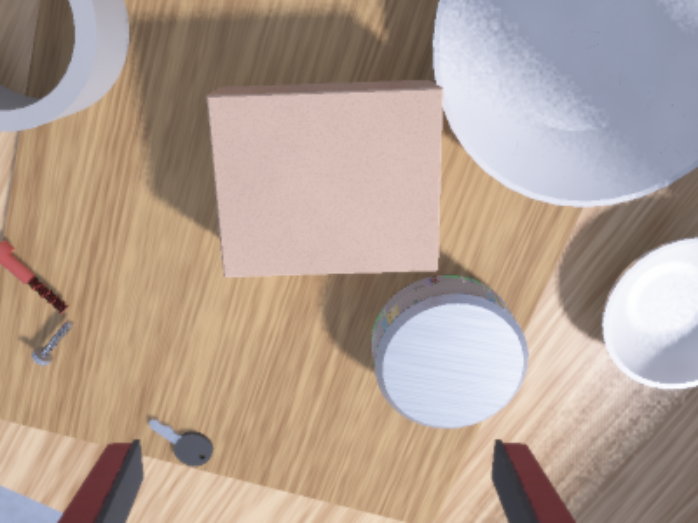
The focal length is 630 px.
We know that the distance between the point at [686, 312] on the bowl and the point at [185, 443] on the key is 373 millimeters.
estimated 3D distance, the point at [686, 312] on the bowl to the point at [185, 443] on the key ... 373 millimeters
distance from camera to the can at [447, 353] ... 409 millimeters
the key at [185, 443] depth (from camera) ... 472 millimeters
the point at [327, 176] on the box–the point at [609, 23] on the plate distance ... 193 millimeters
